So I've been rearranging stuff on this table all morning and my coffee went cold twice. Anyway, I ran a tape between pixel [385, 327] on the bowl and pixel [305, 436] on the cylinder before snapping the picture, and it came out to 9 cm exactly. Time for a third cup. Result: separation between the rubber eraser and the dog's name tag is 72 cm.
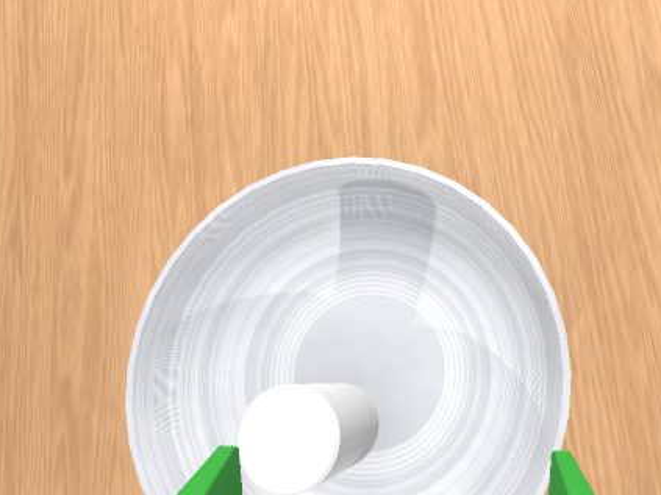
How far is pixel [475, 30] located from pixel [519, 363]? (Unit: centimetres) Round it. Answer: about 20 cm
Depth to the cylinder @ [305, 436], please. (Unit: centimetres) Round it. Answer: about 23 cm
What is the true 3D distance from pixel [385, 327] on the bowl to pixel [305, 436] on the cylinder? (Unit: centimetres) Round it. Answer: 9 cm
